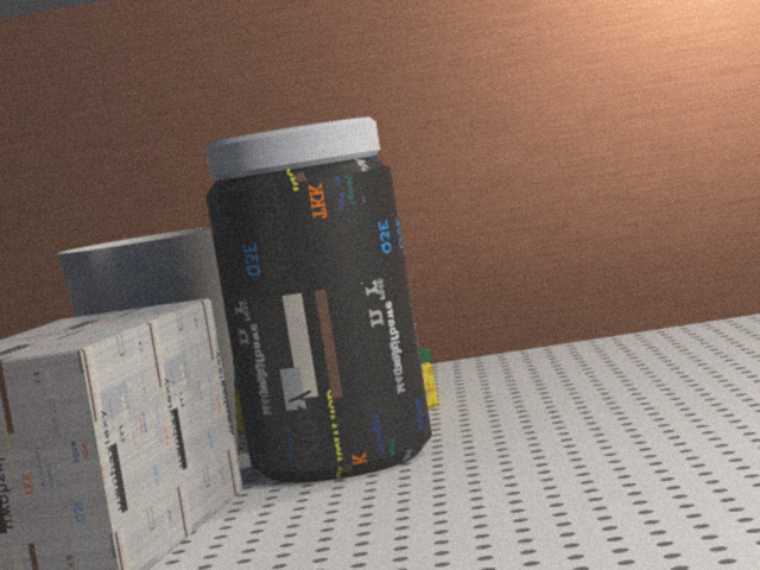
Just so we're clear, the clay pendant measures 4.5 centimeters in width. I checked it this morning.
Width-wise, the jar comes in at 7.1 centimeters.
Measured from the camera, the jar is 57 centimeters away.
